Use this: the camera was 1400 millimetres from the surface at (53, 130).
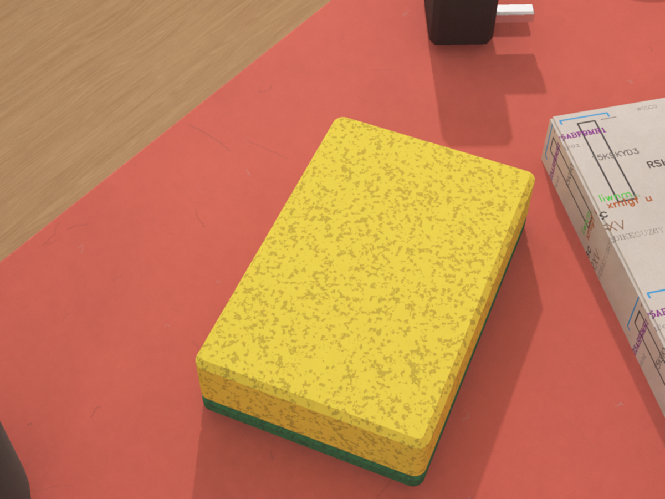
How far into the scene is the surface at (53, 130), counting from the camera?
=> 1400 millimetres
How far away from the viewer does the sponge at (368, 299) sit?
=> 277 millimetres
